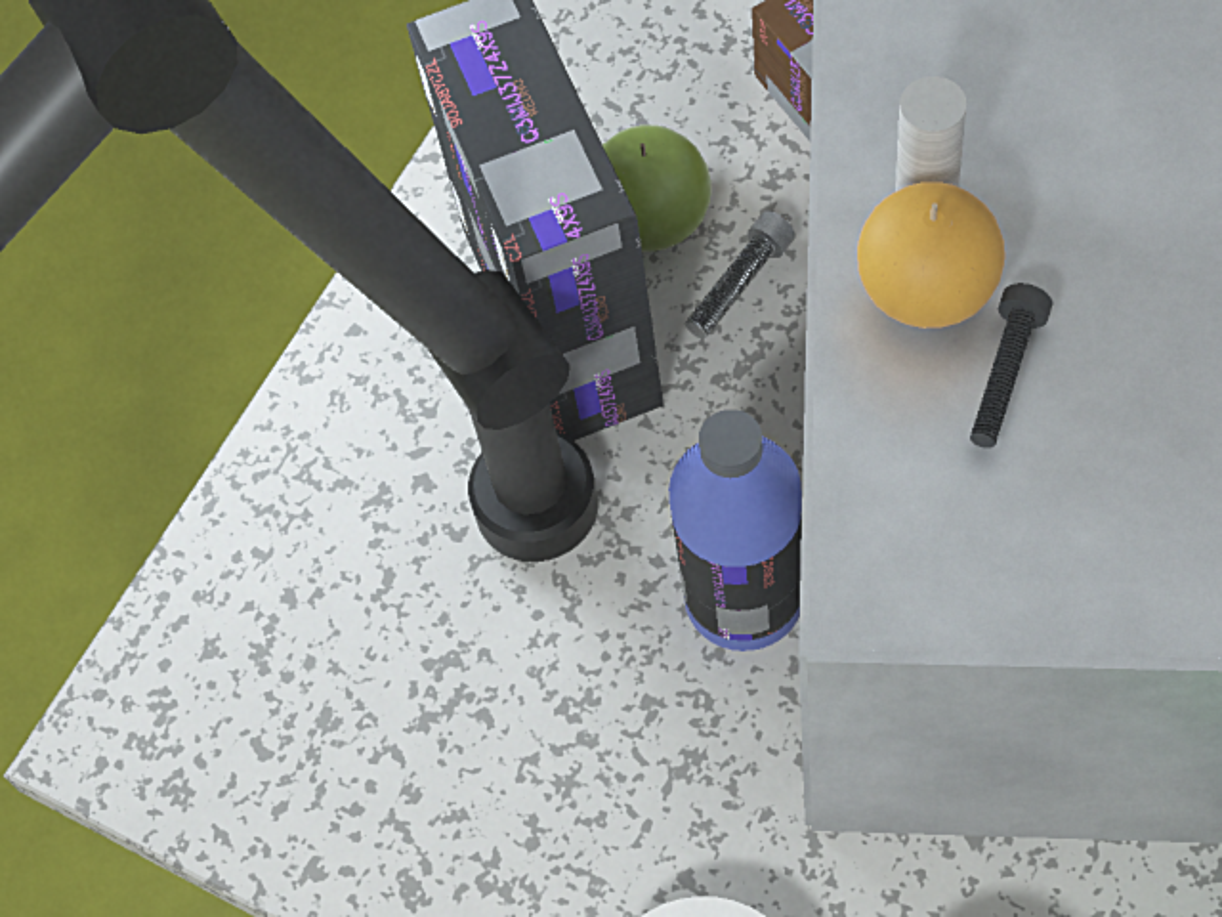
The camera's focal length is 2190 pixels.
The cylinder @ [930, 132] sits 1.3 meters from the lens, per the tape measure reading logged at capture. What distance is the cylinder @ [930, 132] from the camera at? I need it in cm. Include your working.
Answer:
Depth = 130.0 cm (from the question)
No estimate is needed, so the answer is 130.0 cm.
